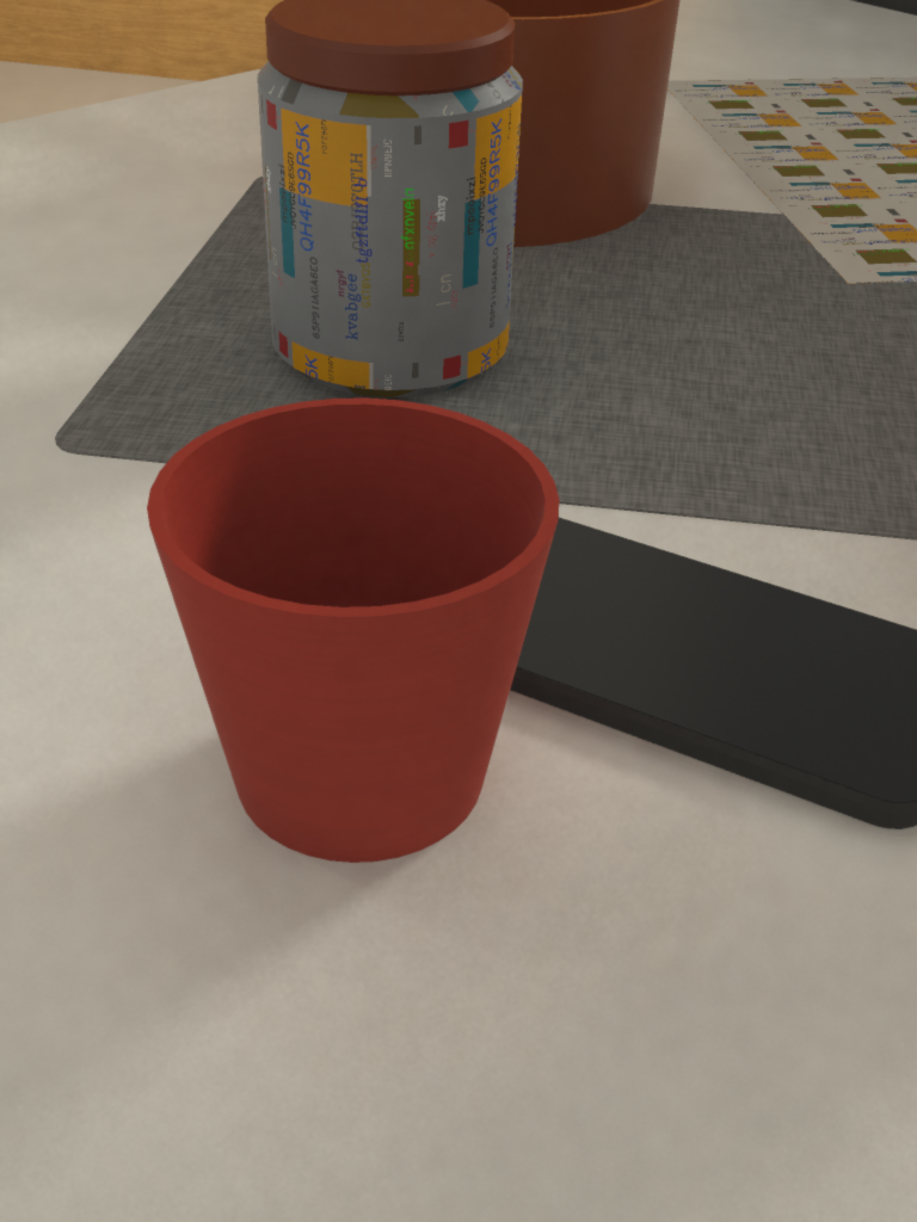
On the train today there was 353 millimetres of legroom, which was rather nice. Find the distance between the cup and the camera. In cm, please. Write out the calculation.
Real span ~ 7.6 cm
Opposite edges: (200, 676), (544, 562)
Span in the image = sqrt((544 - 200)**2 + (676 - 562)**2) = 362 px
Focal length ~ 1380 px
Distance from the camera = focal length * real span / span in the image = 1380 * 7.6 / 362 = 29.0 cm
